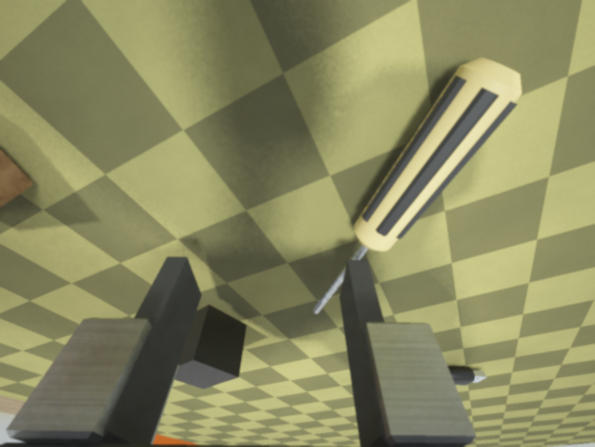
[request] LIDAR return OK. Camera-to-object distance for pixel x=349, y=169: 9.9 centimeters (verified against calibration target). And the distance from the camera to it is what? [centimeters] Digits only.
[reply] 9.9
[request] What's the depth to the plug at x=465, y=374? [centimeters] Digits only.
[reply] 22.1
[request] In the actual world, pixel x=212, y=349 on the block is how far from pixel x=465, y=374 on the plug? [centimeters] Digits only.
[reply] 21.7
